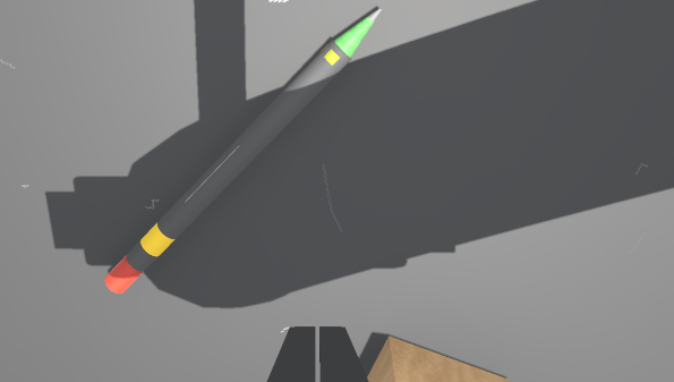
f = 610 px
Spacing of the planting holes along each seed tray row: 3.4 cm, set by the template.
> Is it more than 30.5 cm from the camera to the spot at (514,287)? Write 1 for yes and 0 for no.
0
